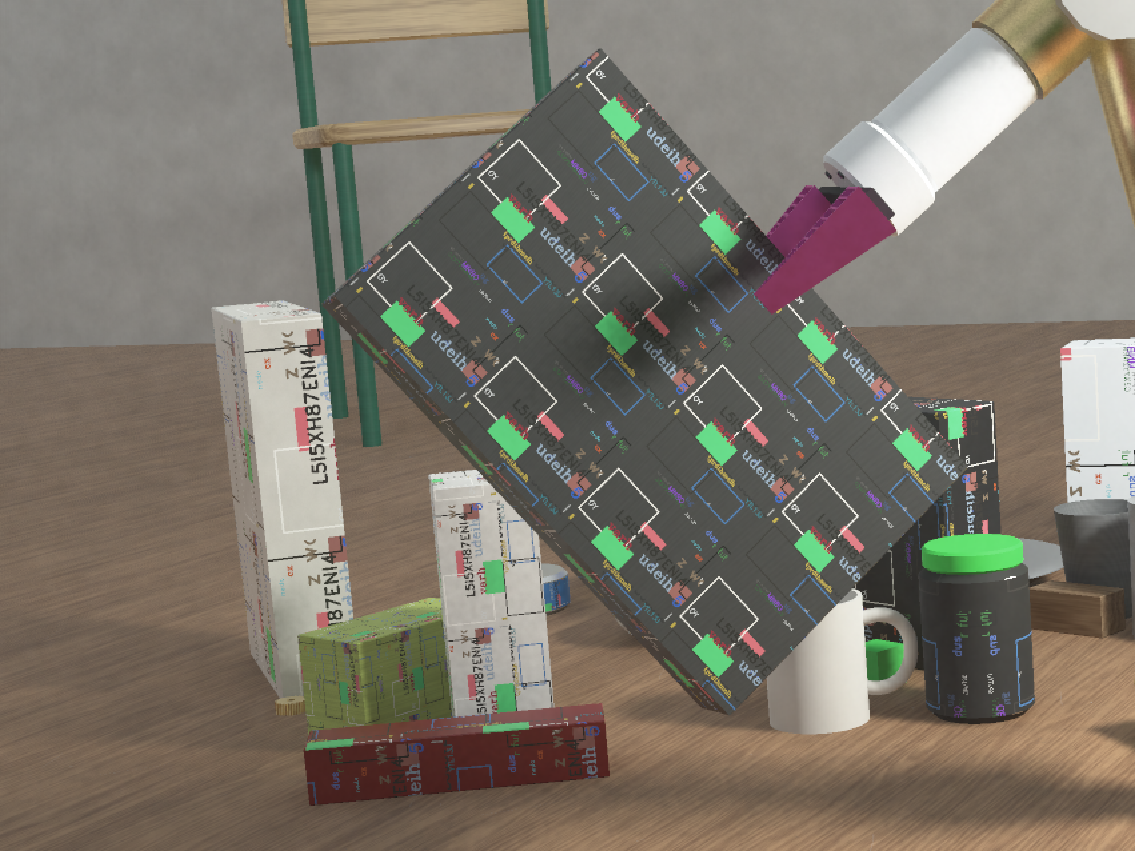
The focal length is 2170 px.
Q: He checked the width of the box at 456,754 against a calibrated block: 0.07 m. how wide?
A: 0.07 m
